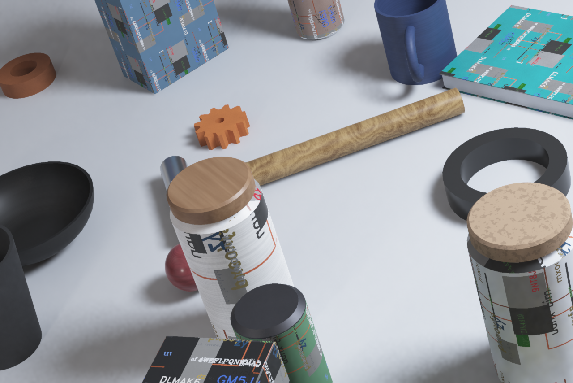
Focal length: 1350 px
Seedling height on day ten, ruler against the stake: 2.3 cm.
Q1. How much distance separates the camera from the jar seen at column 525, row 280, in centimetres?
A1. 89.3 cm

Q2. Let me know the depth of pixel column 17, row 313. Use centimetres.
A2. 112 cm

